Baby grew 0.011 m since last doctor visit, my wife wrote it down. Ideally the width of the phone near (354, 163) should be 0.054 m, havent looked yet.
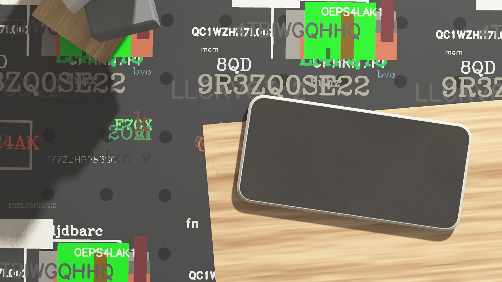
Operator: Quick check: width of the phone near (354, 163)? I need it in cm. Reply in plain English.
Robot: The phone near (354, 163) measures 7.1cm across.
